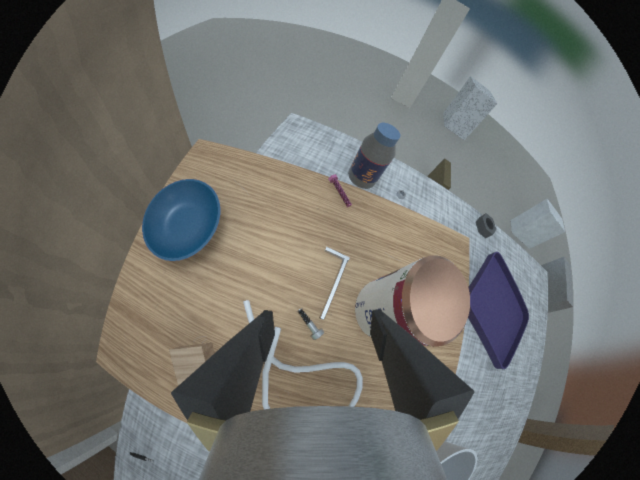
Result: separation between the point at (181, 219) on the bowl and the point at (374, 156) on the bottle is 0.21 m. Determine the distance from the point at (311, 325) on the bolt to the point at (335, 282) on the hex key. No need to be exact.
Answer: 0.05 m.
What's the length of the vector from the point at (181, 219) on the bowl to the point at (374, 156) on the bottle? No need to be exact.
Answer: 0.21 m.
